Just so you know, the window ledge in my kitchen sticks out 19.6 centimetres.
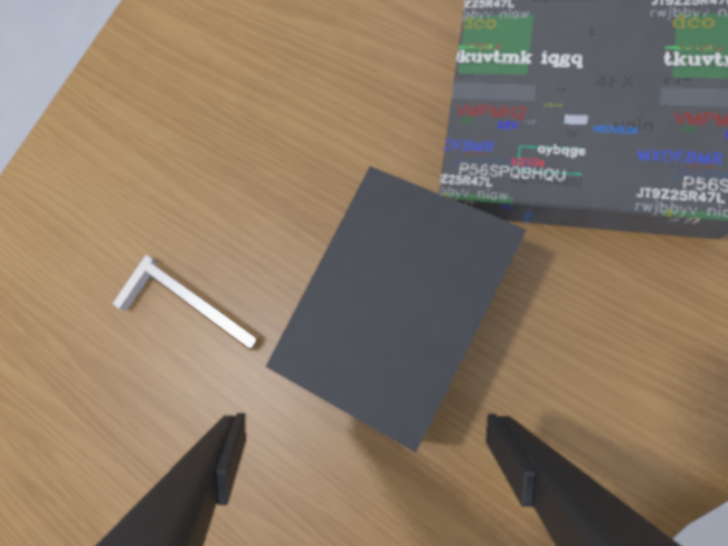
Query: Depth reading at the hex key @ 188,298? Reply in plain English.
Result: 20.5 centimetres.
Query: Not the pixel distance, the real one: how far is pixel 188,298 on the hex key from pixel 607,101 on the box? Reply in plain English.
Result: Around 16.4 centimetres.
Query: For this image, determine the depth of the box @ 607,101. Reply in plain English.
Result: Close to 18.1 centimetres.
